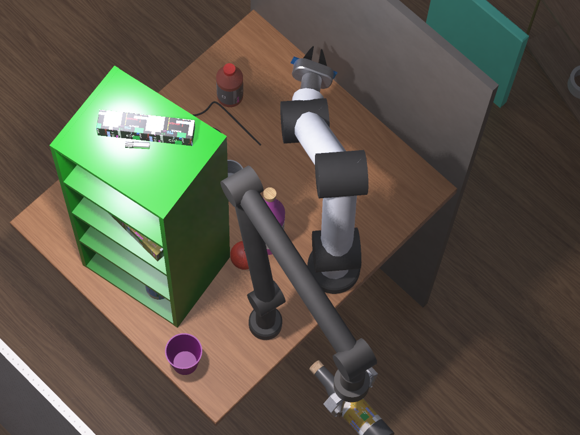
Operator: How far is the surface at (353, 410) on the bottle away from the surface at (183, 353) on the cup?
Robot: 1.8 ft
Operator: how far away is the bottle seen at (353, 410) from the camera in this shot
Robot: 11.2 ft
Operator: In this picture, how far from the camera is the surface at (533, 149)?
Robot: 16.5 ft
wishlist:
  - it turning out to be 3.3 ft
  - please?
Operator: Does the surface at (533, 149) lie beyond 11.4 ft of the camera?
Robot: yes
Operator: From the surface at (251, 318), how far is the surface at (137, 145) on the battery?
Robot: 2.4 ft
